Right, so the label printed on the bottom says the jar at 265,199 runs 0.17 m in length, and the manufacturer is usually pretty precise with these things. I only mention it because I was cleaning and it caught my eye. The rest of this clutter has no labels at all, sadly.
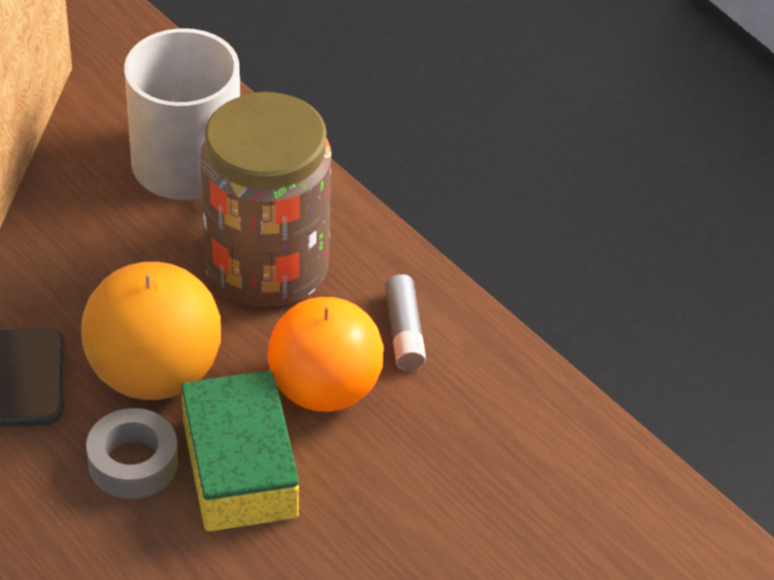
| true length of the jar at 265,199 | 0.17 m |
